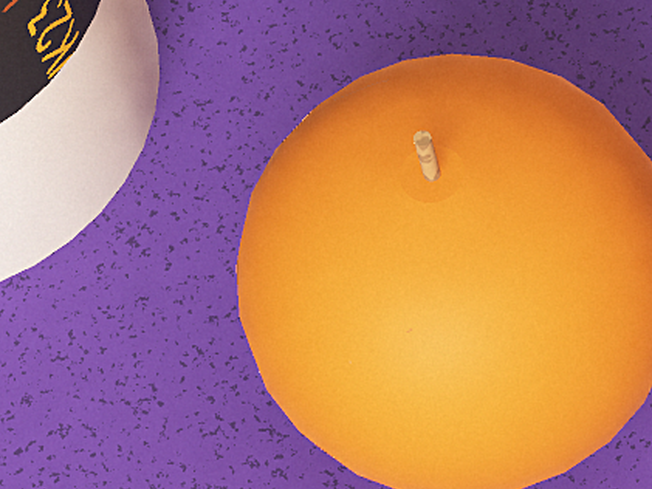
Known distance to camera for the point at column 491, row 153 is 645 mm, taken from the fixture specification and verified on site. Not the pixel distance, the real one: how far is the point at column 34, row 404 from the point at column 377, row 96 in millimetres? 72
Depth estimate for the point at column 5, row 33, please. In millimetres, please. 664
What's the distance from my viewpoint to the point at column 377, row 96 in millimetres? 655
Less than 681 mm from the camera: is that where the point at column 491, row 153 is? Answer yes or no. yes
